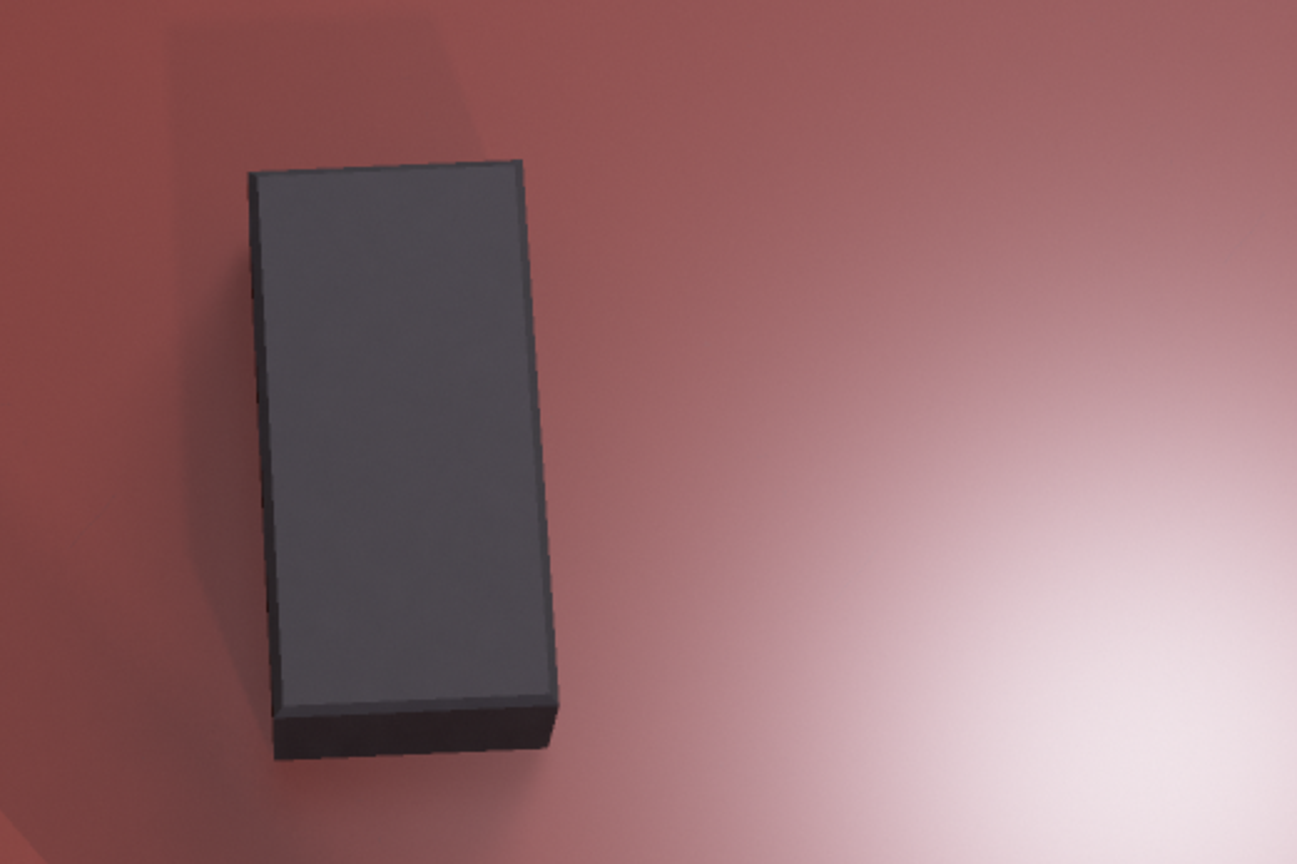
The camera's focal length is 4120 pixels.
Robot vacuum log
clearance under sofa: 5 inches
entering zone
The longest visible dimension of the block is 2 inches.
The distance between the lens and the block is 16 inches.
